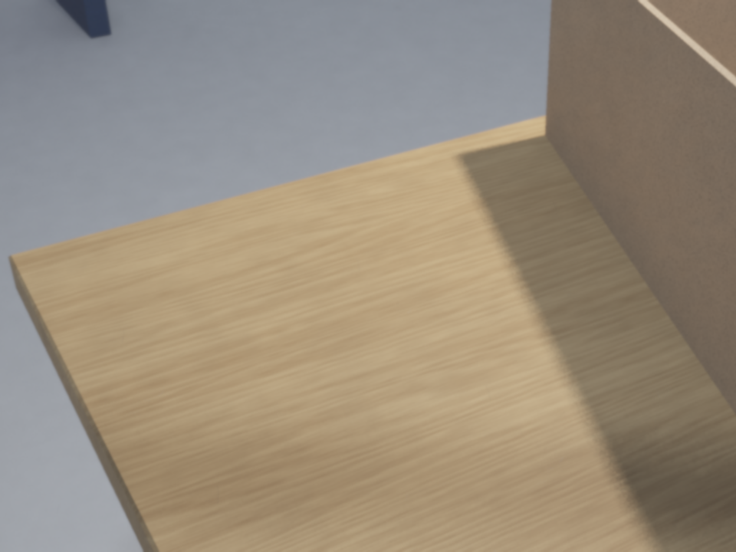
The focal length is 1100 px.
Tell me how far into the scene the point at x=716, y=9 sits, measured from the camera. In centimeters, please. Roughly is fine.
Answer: about 87 cm
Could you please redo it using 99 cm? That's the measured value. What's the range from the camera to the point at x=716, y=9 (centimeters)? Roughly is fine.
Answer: 99 cm
